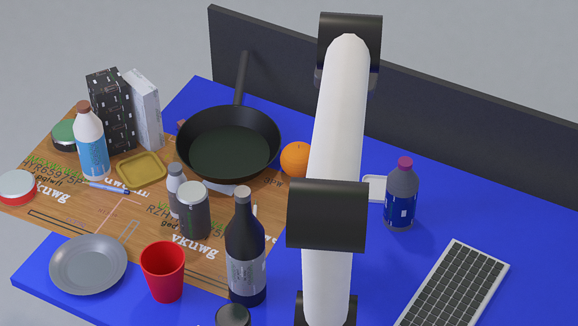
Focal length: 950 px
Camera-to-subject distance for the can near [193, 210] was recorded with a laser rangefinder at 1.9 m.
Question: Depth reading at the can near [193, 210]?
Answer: 1.9 m.

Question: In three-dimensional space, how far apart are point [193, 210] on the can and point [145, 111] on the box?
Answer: 0.3 m.

